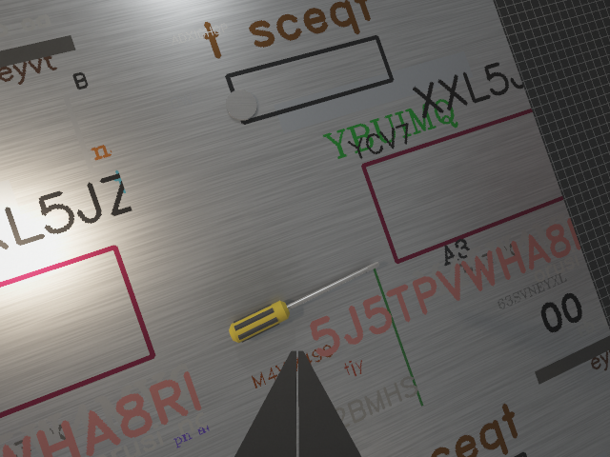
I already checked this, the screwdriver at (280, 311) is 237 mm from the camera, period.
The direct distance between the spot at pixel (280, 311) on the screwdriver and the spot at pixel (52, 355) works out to 161 mm.
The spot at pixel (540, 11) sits 1181 mm from the camera.
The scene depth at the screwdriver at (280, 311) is 237 mm.
